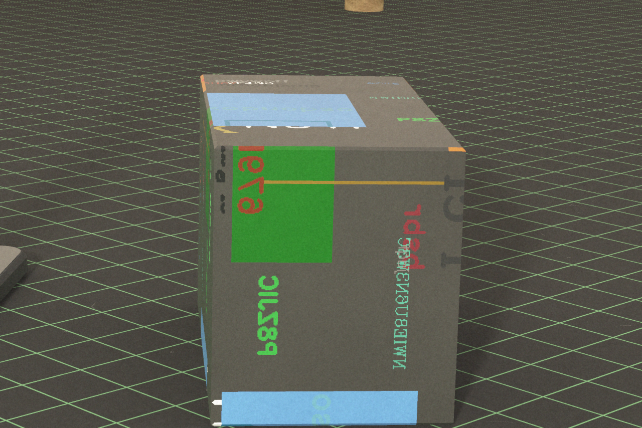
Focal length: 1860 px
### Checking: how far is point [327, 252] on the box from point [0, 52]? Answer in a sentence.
The distance is about 65.6 cm.

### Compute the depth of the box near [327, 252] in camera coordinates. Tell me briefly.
Roughly 47.1 cm.

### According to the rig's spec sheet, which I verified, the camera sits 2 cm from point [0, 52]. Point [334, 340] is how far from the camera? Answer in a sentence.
I'd estimate 47.7 cm.

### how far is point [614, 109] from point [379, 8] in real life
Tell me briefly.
Roughly 39.5 cm.

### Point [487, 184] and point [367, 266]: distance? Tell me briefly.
roughly 30.7 cm

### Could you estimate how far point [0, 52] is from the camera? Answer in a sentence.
I think there's been a mix-up: it looks like 109 cm, not 2 cm.

